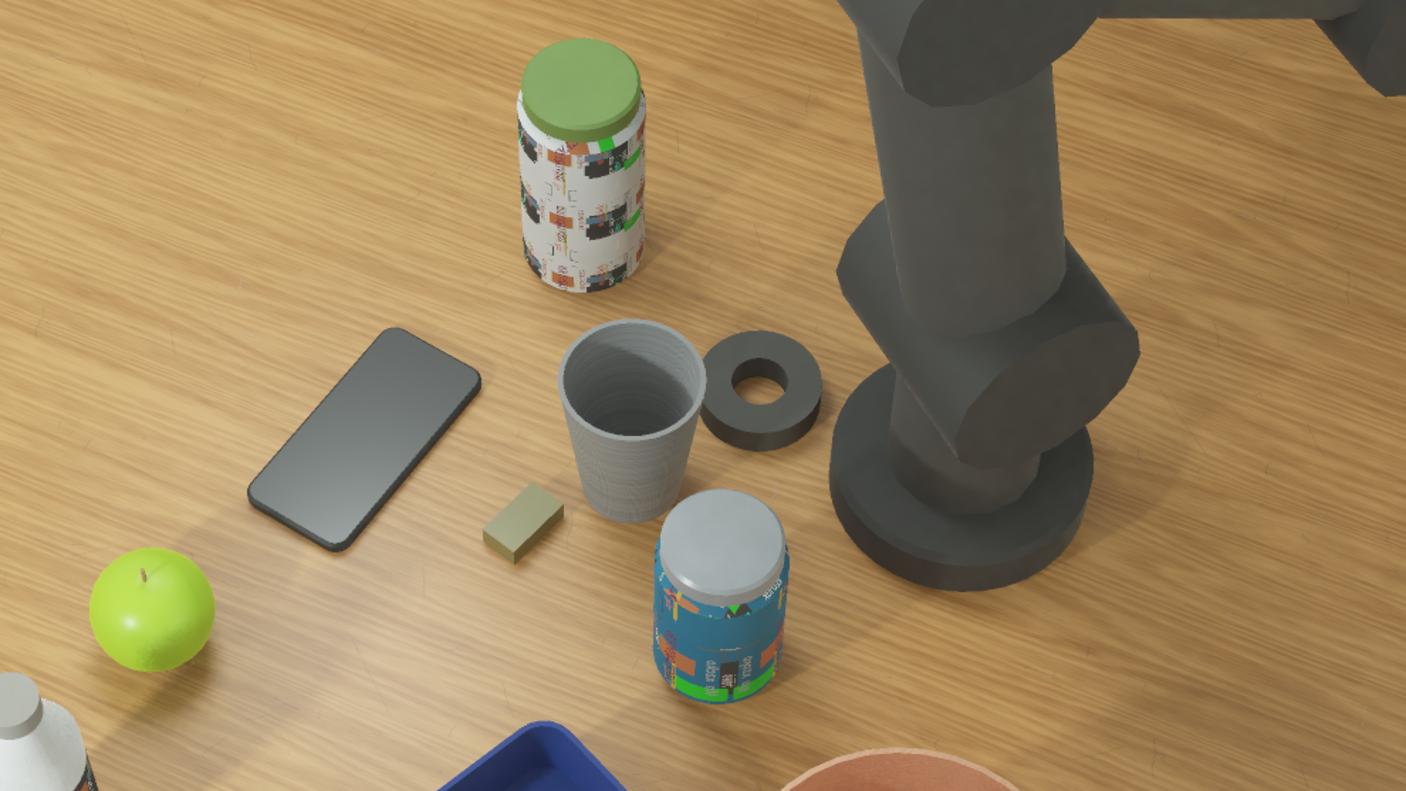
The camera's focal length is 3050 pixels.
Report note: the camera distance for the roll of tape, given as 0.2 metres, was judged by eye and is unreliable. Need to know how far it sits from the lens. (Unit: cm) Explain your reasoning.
Actual size: about 6.4 cm
Opposite edges: (706, 388), (819, 394)
Apparent size = sqrt((819 - 706)^2 + (394 - 388)^2) = 113 px
Depth = focal length * actual size / apparent size = 3050 * 6.4 / 113 = 172.7 cm
